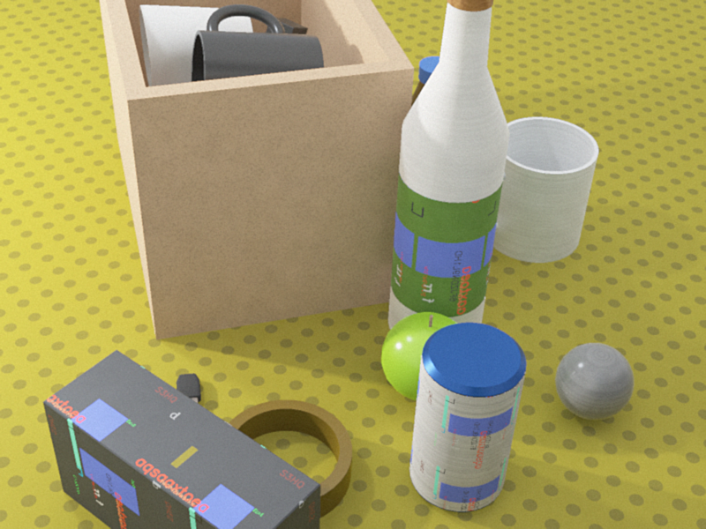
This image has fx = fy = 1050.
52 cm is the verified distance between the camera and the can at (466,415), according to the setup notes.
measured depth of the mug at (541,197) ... 70.4 cm
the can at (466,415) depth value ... 52 cm
